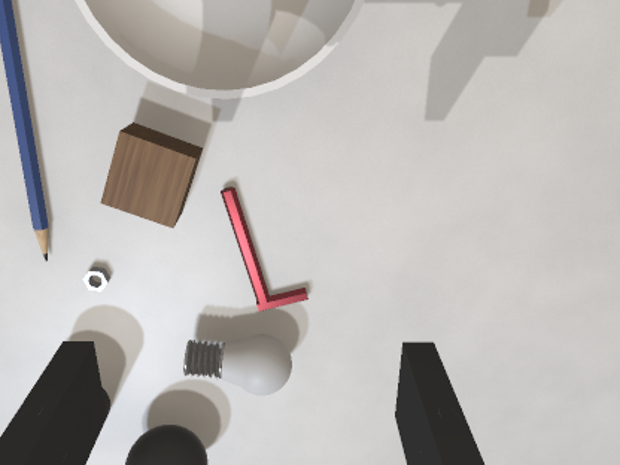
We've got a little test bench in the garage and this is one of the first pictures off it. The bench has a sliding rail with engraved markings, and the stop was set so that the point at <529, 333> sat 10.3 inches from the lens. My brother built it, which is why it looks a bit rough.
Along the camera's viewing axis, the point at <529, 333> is 10.3 inches out.
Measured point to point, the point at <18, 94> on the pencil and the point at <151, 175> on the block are 2.4 inches apart.
